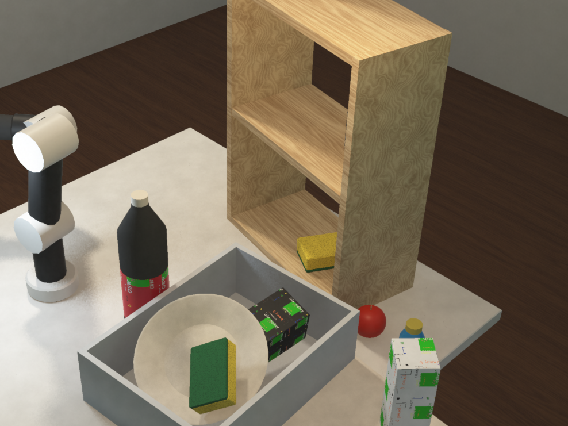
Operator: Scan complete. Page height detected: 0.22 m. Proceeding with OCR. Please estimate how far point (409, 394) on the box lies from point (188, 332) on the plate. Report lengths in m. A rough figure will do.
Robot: Approximately 0.4 m.
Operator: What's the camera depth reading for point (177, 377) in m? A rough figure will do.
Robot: Approximately 1.6 m.
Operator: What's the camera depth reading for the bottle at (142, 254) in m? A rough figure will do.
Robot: Approximately 1.6 m.
